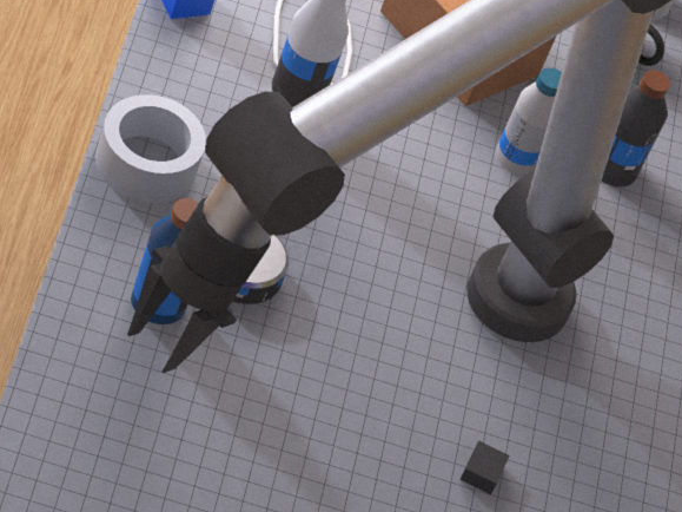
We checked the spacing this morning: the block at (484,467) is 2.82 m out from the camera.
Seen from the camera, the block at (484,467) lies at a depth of 2.82 m.
